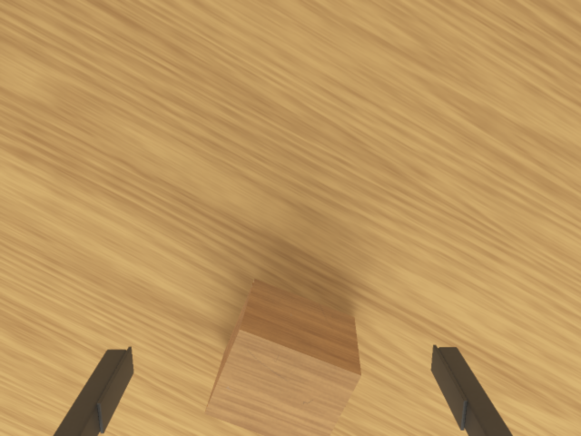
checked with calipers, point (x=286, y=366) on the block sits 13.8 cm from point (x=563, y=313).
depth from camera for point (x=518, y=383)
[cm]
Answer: 25.9
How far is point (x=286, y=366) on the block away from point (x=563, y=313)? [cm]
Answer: 13.8
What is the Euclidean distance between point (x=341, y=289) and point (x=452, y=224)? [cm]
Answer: 6
